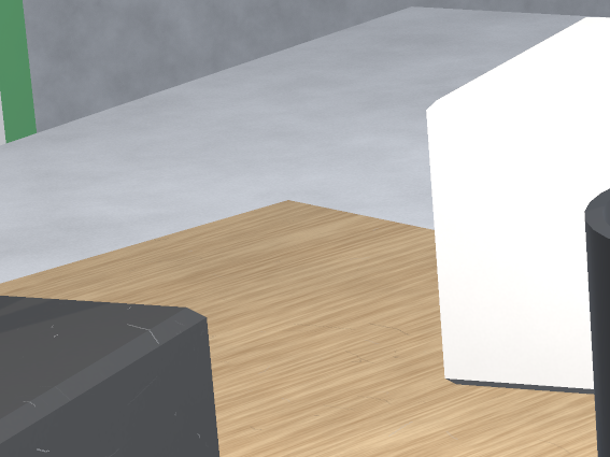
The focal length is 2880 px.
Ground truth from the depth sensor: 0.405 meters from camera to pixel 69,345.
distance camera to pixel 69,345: 0.405 meters
